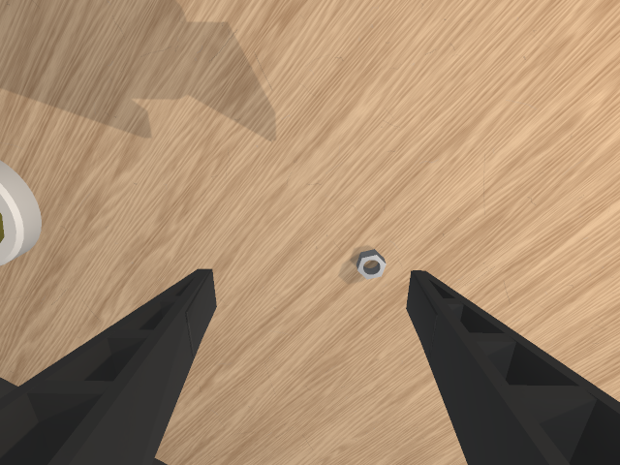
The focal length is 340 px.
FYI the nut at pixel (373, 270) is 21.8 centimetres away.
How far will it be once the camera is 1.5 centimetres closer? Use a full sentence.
That comes to 20.3 centimetres.
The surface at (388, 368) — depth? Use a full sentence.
The camera depth at the surface at (388, 368) is 25.5 centimetres.
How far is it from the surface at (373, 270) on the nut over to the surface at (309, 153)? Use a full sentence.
In the real scene, the surface at (373, 270) on the nut and the surface at (309, 153) are separated by 8.5 centimetres, point to point.
